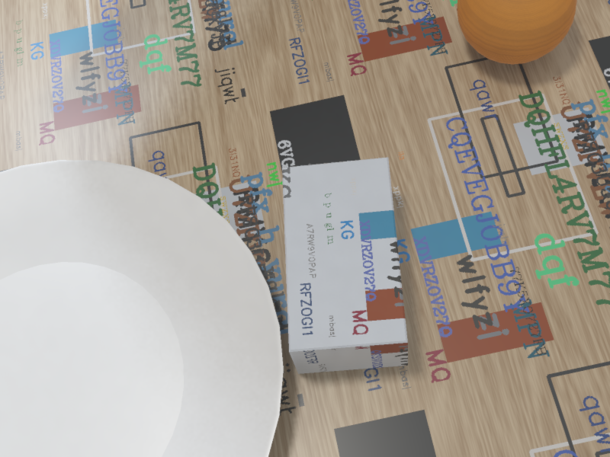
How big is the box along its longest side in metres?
0.108

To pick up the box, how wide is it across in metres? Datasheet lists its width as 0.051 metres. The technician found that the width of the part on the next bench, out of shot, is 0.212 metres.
0.051

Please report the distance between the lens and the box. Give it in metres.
0.375

